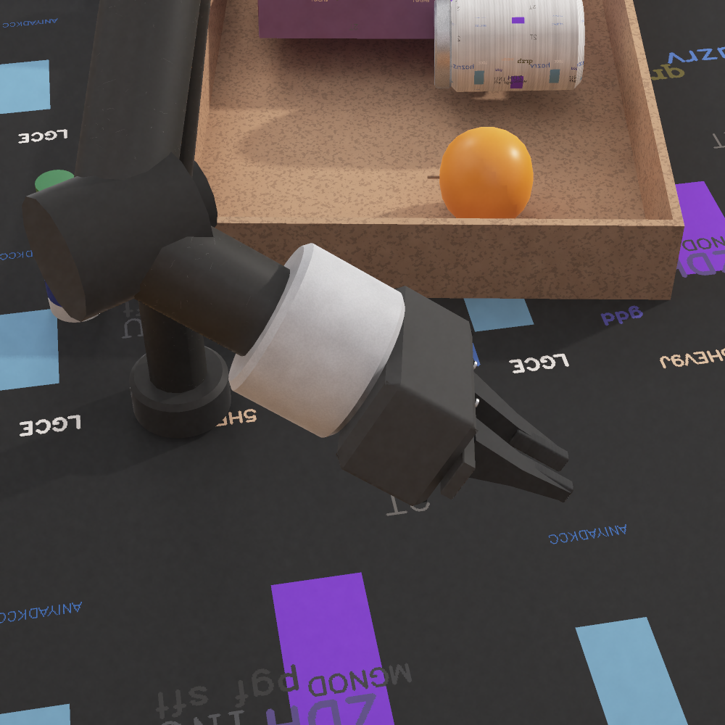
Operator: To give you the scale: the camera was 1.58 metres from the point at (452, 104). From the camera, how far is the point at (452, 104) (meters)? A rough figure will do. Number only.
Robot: 1.58
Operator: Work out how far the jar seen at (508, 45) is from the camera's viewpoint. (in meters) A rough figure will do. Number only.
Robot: 1.48
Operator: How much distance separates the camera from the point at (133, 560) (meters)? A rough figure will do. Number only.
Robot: 1.13
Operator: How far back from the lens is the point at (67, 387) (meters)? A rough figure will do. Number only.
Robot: 1.27
